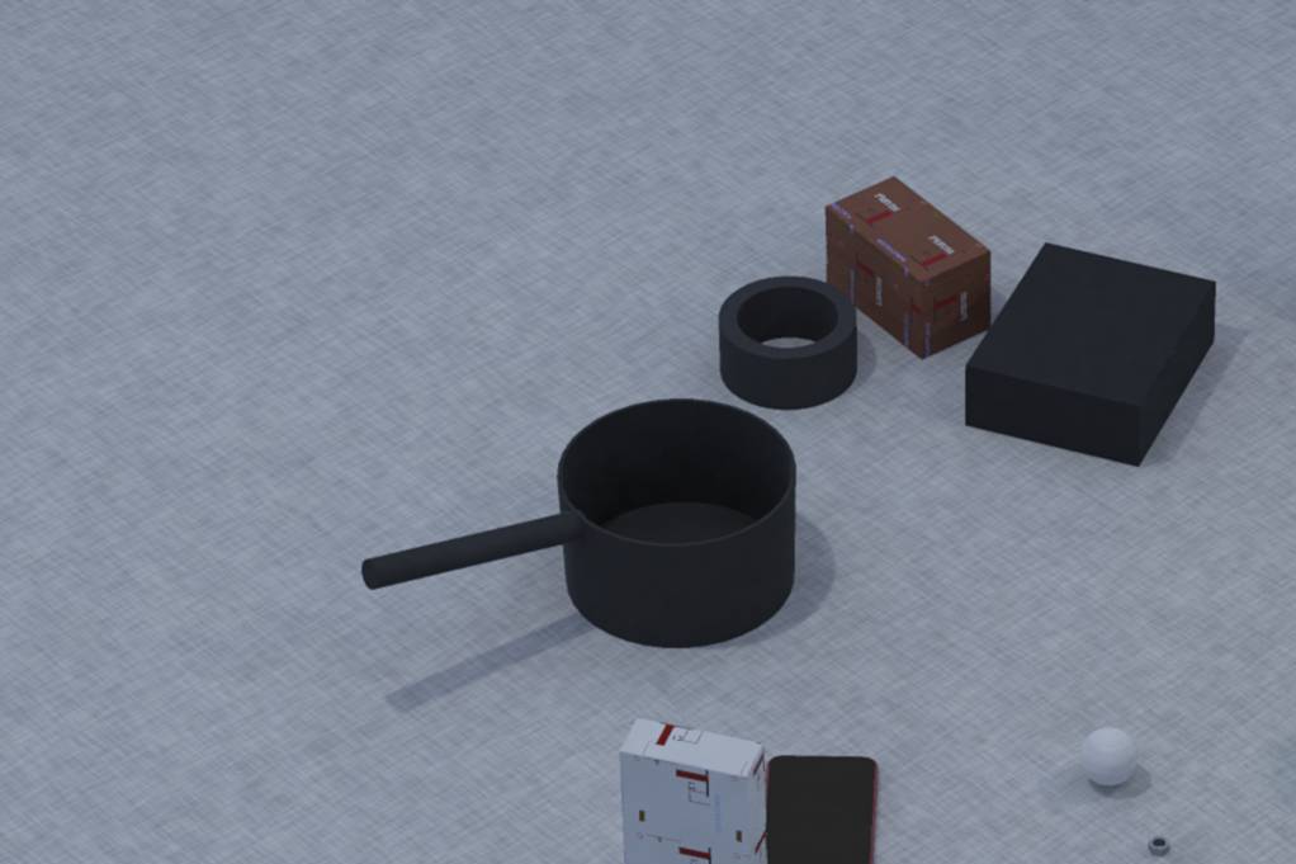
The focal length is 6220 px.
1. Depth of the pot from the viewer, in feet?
14.8 ft
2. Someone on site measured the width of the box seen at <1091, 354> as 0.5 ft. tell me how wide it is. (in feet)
0.5 ft
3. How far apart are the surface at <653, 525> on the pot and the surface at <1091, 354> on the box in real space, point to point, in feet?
1.1 ft
